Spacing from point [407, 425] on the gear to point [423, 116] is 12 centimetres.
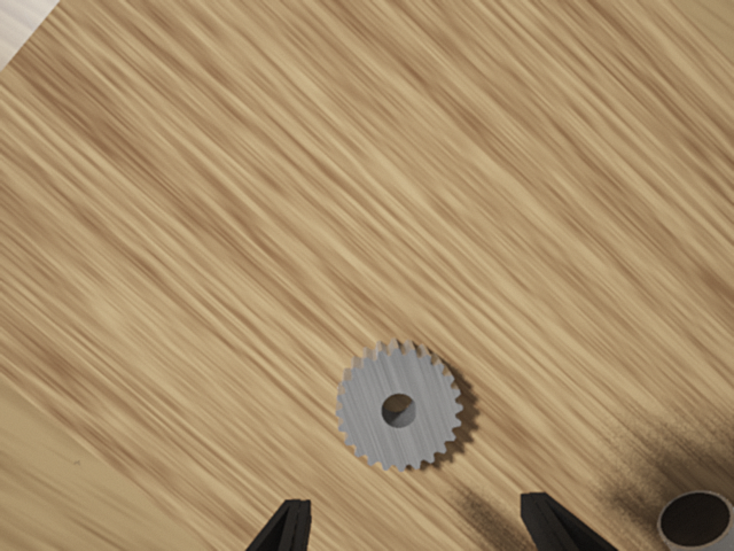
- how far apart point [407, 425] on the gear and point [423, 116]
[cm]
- 12 centimetres
